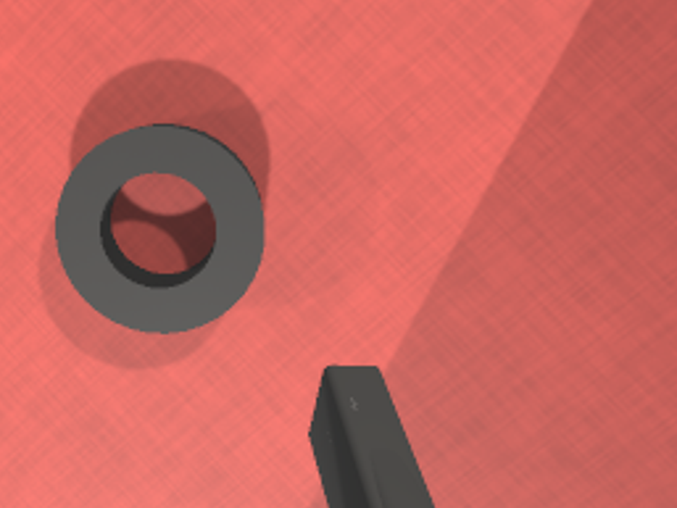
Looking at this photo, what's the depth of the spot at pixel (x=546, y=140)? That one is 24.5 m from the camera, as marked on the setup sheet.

24.5 m can't be right. It looks like about 24.5 cm.

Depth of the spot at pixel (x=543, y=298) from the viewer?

25.3 cm

